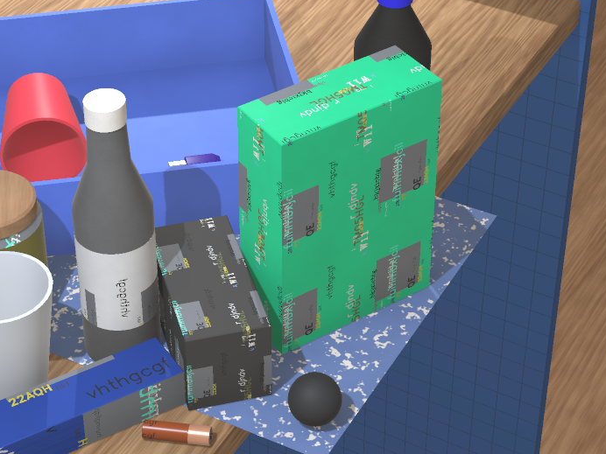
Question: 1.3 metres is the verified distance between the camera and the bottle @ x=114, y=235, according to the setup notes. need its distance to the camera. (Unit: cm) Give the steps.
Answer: Depth ≈ 130.0 cm, as given
No estimate is needed, so the answer is 130.0 cm.
